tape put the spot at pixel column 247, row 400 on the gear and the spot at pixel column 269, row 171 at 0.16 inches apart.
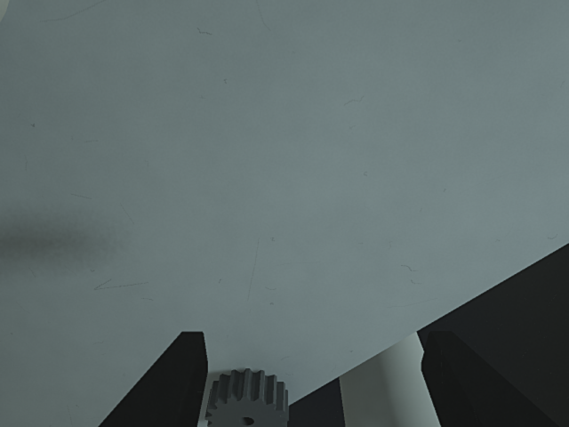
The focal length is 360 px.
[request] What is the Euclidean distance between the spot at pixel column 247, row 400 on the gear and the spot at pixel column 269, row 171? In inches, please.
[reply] It looks closer to 5.8 inches, so I'd double-check that 0.16 inches.
